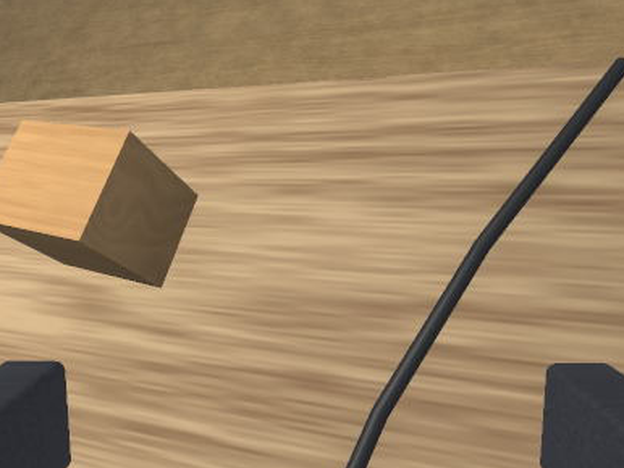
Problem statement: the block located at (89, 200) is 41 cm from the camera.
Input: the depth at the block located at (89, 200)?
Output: 41 cm
